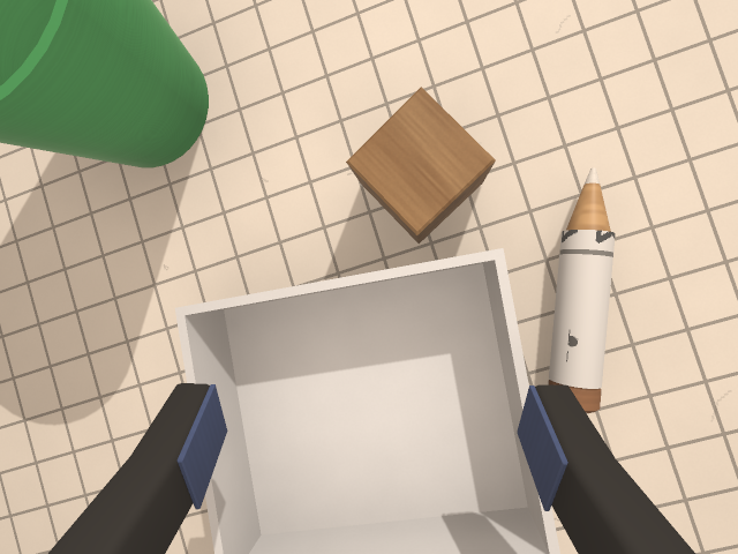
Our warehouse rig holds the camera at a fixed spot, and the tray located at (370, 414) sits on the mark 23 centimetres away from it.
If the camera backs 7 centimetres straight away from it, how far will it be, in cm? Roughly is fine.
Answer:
30 centimetres
